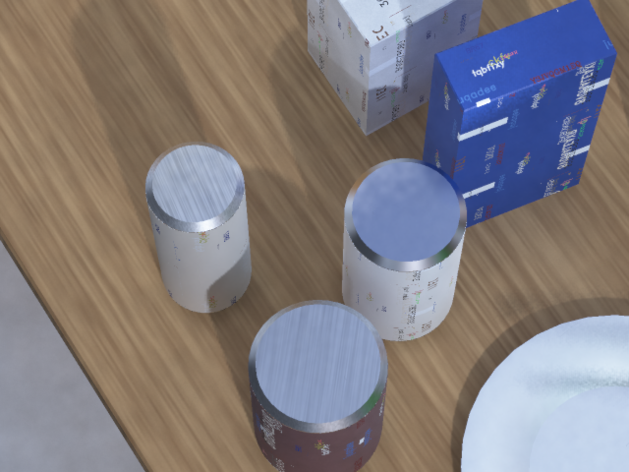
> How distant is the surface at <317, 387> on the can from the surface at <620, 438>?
It's about 20.3 cm.
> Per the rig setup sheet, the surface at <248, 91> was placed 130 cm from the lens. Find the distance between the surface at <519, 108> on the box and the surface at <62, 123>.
I get 32 cm.
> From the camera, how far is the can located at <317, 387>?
The depth is 110.7 cm.
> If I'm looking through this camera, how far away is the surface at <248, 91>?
It's 130 cm, as stated.
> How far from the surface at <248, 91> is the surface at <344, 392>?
It comes to 26.9 cm.
